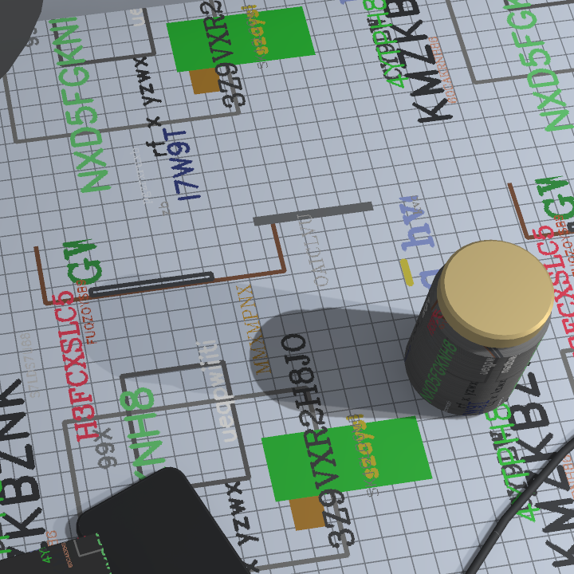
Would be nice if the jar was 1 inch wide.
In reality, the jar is 3 inches wide.
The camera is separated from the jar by 40 inches.
